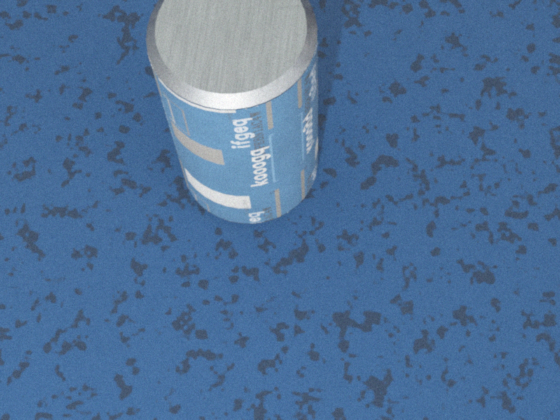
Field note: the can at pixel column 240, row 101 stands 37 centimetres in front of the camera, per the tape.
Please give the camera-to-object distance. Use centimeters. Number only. 37
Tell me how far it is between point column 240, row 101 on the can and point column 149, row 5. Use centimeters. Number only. 18.3
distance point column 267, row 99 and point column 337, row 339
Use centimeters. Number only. 13.5
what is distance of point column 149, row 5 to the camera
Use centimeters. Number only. 53.1
